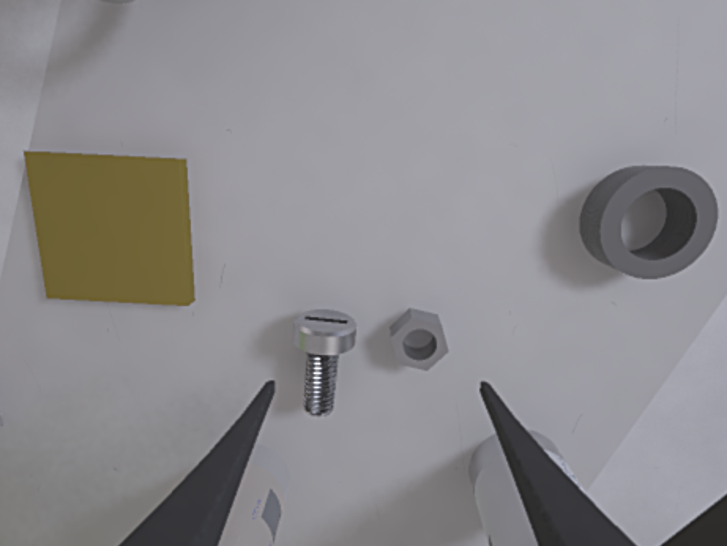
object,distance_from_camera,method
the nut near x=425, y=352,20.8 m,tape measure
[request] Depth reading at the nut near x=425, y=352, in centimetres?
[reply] I think there's been a mix-up: it looks like 20.8 centimeters, not 20.8 m.
